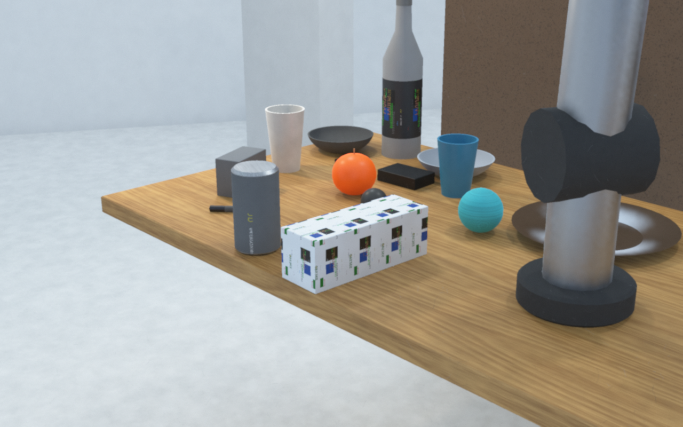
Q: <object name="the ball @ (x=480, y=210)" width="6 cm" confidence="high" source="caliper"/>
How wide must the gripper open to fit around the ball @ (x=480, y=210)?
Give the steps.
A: Physical size = 6.0 cm, as given
There's nothing to calculate: the width is 6.0 cm.
